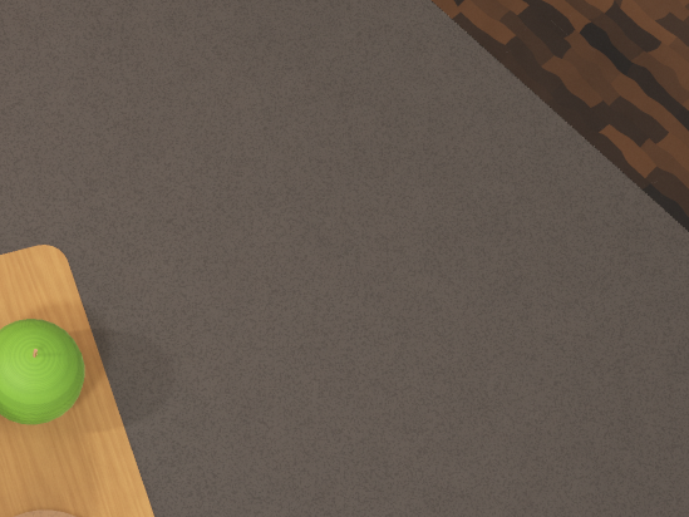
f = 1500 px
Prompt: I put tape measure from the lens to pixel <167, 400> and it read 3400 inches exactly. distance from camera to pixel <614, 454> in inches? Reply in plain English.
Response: About 44.3 inches from the camera.

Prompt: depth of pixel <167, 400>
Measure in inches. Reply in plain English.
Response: I think there's been a mix-up: it looks like 41.5 inches, not 3400 inches.

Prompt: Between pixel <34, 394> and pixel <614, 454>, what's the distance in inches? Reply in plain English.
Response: It comes to 17 inches.

